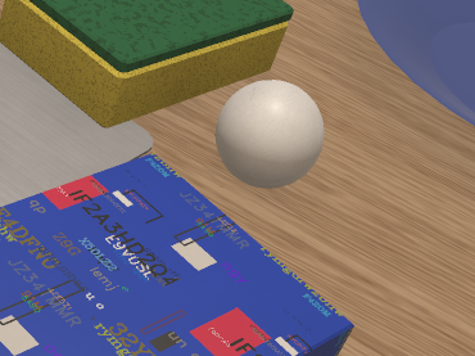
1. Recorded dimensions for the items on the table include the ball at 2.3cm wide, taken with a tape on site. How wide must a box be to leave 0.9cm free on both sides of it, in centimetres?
That would be 4.1cm.
